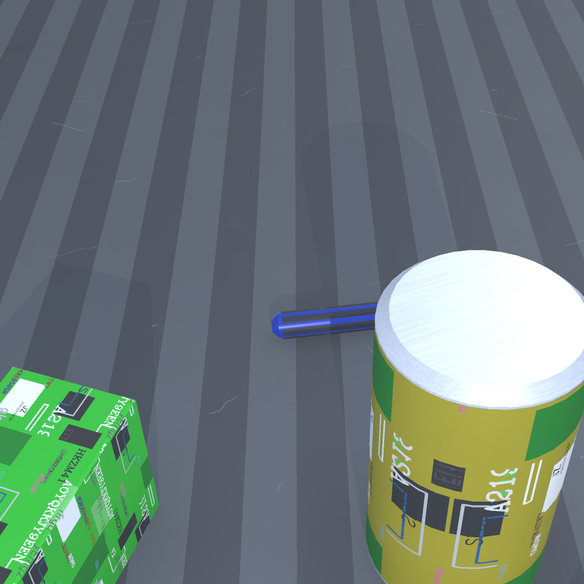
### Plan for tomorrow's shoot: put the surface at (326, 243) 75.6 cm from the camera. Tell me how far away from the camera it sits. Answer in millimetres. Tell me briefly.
It's about 484 mm away.

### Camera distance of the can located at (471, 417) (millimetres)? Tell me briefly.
Its depth is about 247 mm.

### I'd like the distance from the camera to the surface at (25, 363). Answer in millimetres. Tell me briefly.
That's 425 mm.

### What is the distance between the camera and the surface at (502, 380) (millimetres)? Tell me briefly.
Its depth is about 245 mm.

